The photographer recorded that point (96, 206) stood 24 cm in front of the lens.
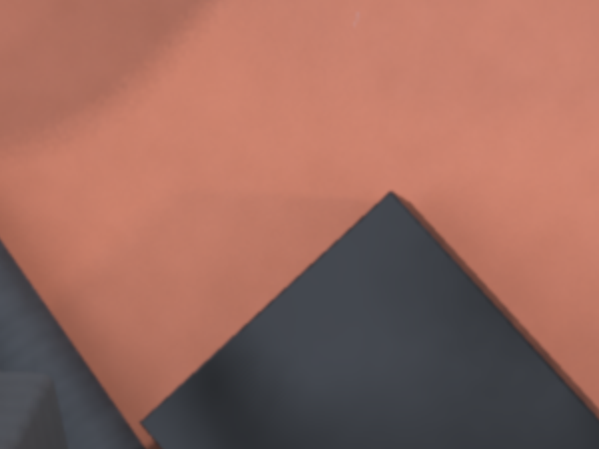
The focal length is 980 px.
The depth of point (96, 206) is 24 cm.
